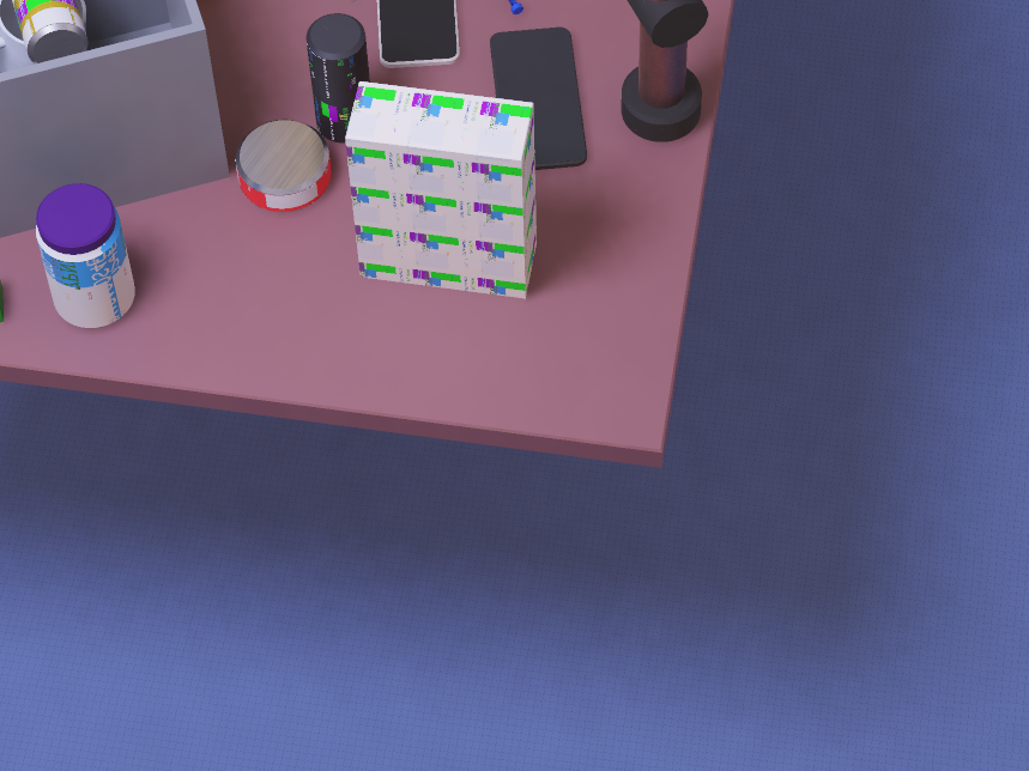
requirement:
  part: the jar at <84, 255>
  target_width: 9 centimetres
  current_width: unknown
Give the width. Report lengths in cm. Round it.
7 centimetres
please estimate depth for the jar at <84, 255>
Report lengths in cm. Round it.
262 centimetres
